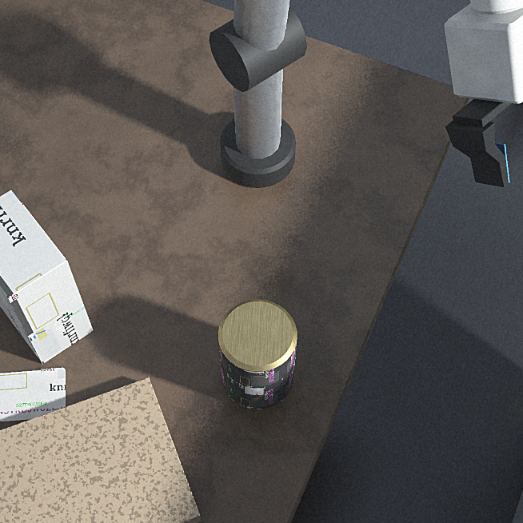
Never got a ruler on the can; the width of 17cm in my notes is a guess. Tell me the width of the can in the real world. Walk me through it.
Depth ≈ 90.9 cm
Opposite edges: (220, 354), (295, 354)
Apparent span = 295 - 220 = 75 px
Focal length ≈ 980 px
Physical span = depth × apparent span / focal length = 90.9 × 75 / 980 = 7.0 cm
